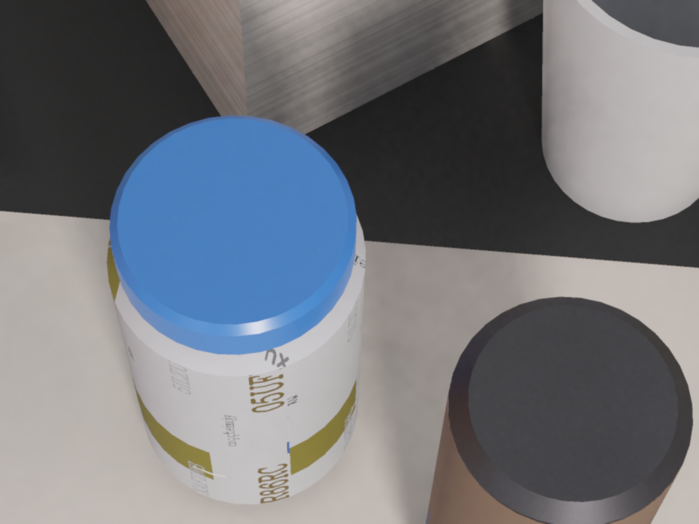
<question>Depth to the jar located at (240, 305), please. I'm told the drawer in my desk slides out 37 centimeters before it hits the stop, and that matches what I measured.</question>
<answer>around 41.2 centimeters</answer>
